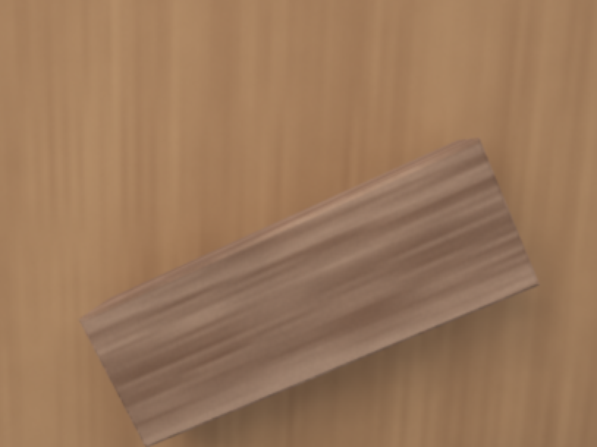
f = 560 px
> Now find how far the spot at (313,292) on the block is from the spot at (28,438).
Looks like 3.7 inches.
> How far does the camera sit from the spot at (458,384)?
Roughly 5.7 inches.
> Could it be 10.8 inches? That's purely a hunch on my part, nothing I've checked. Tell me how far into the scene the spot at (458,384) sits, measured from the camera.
5.7 inches.
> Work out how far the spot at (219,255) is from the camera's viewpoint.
4.8 inches.
